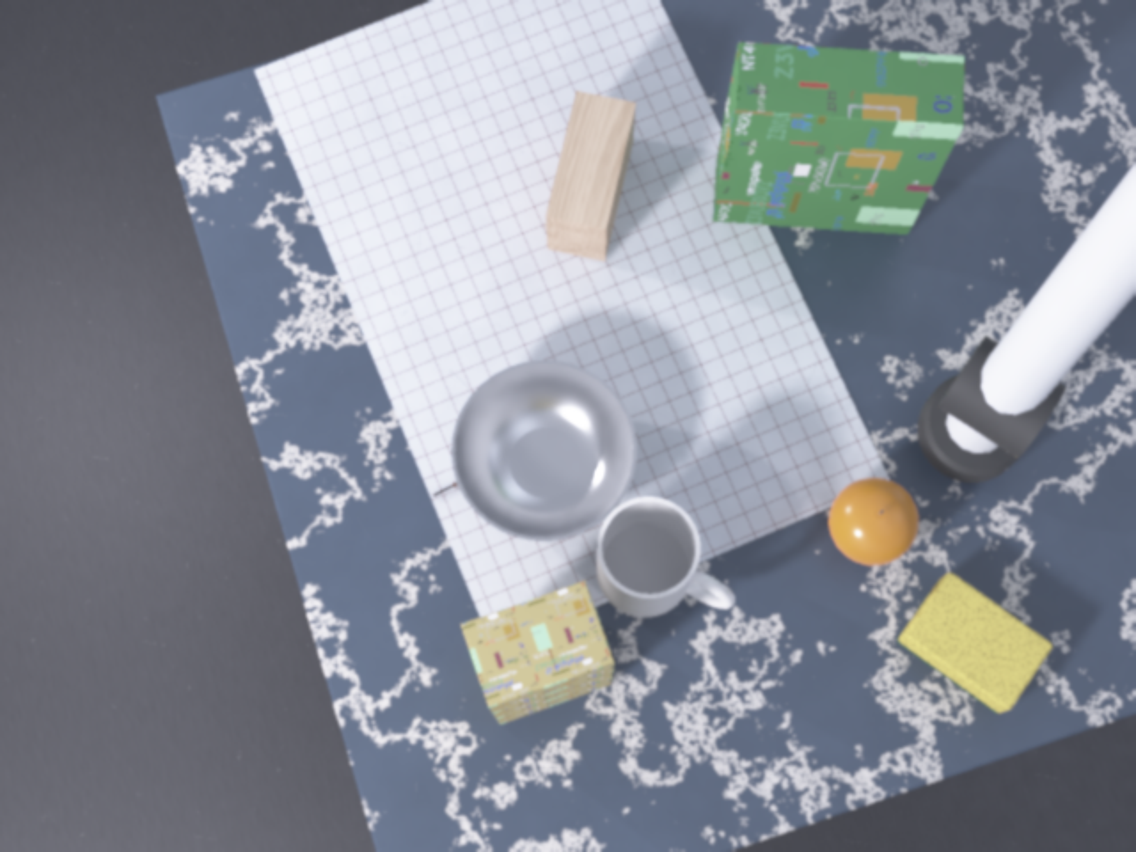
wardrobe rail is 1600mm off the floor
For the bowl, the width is 144mm.
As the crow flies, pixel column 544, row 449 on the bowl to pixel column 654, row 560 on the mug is 125mm.
